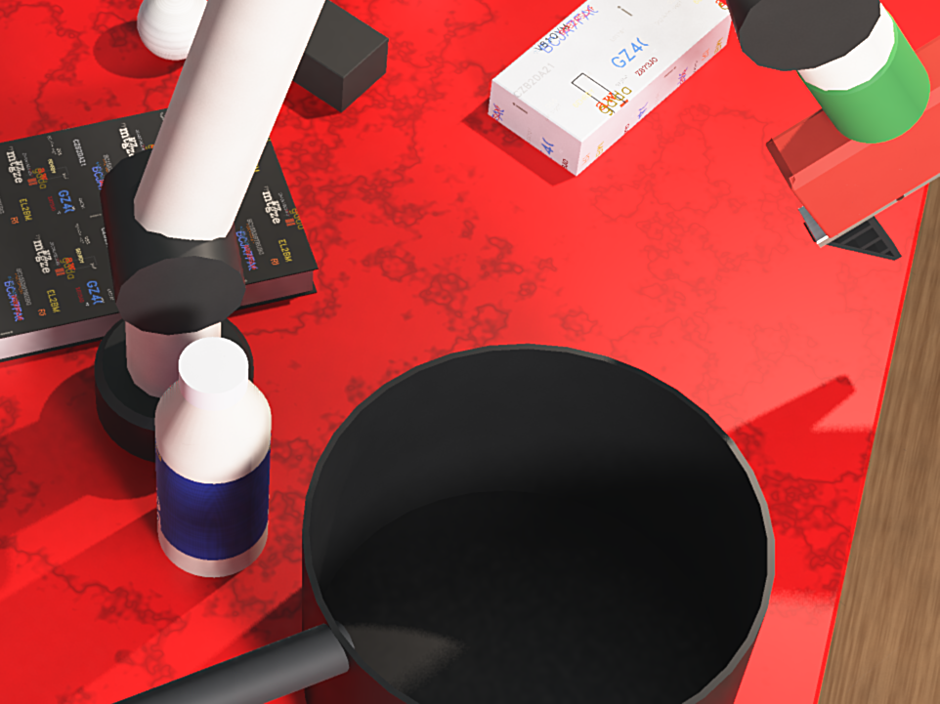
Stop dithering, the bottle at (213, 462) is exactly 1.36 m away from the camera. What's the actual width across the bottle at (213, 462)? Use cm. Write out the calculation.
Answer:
Depth ≈ 136.0 cm, as given
Endpoints: (155, 456), (270, 456)
Apparent size = 270 - 155 = 115 px
Focal length ≈ 2940 px
Physical size = depth · apparent size / focal length = 136.0 · 115 / 2940 = 5.3 cm
